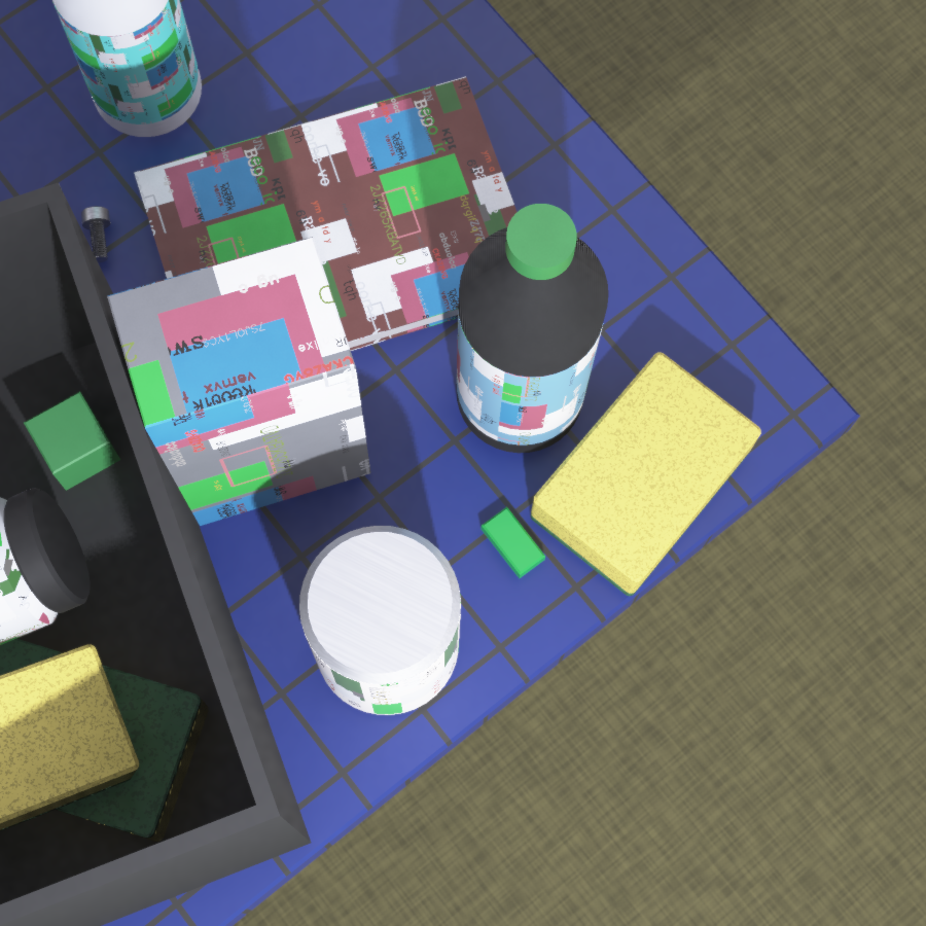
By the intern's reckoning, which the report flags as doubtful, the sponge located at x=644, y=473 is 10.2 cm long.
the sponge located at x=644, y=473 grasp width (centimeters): 7.1
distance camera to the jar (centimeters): 77.3
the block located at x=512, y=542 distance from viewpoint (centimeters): 87.2
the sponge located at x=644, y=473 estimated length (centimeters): 11.1
